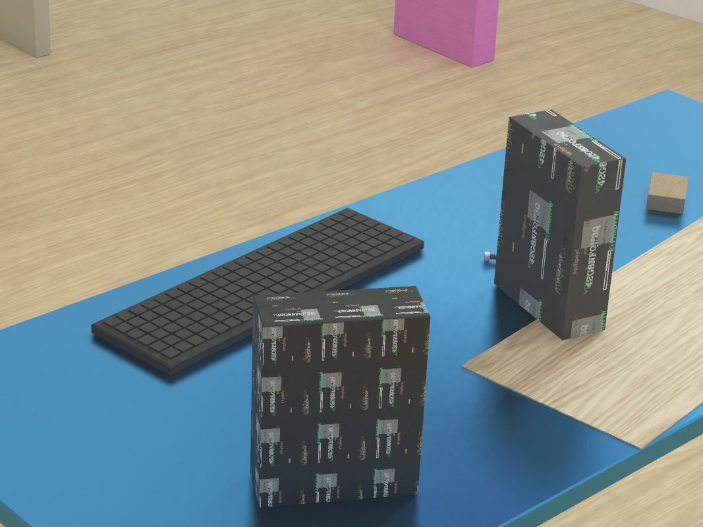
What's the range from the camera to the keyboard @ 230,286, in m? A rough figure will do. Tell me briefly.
Looks like 2.1 meters.
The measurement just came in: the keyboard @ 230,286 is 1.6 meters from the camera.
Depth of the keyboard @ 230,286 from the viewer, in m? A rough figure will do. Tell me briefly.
1.6 meters from the camera.
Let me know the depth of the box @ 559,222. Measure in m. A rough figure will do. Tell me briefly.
1.5 meters from the camera.
